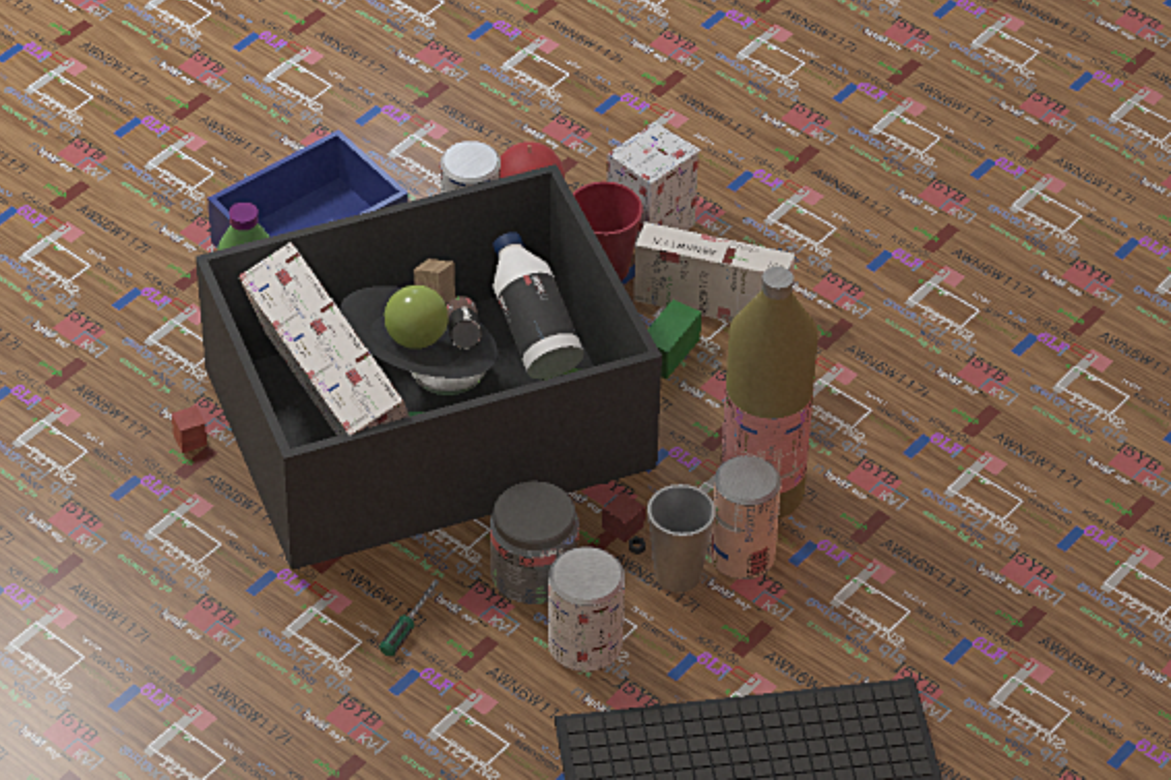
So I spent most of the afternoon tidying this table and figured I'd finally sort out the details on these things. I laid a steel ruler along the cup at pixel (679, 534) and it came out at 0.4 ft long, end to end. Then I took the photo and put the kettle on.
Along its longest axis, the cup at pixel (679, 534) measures 0.4 ft.
